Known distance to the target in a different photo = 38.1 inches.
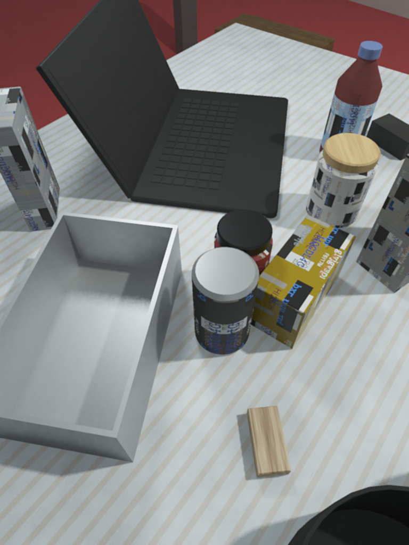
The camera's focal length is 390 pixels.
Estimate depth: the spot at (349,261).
Approx. 21.2 inches
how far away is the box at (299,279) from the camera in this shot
Approx. 16.6 inches
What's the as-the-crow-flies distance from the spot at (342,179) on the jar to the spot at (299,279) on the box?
Approx. 6.7 inches
